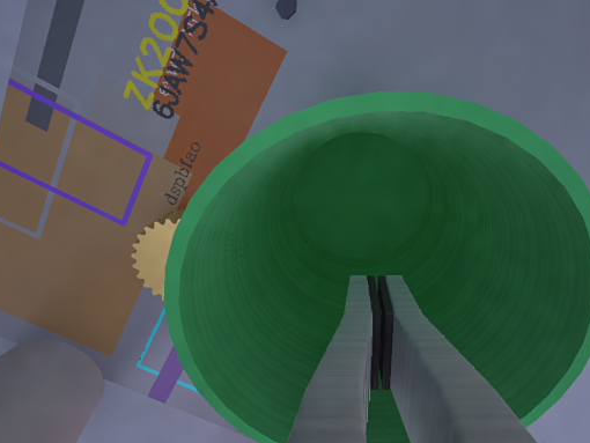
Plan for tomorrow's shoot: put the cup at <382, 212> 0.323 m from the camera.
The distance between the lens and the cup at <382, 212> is 0.154 m.
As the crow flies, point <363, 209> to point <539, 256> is 0.081 m.
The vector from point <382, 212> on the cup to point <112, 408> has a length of 0.194 m.
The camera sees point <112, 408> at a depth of 0.22 m.
